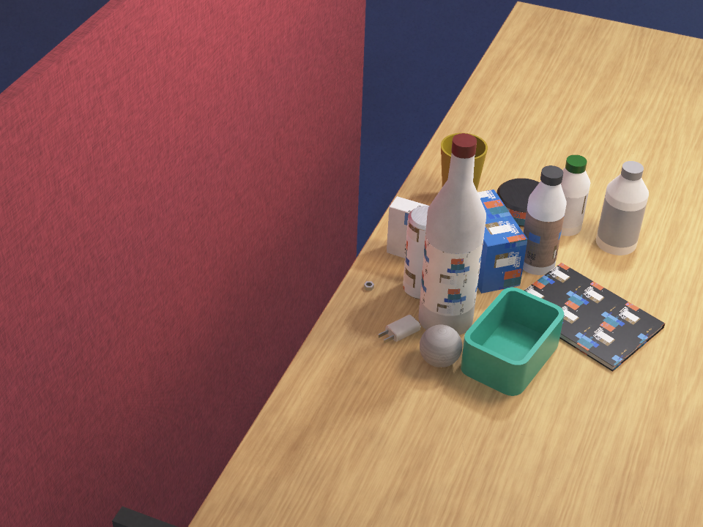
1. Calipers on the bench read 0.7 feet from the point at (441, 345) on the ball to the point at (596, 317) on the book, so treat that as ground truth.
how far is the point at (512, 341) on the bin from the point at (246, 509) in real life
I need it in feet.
1.3 feet
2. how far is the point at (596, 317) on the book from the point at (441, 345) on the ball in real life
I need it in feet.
0.7 feet
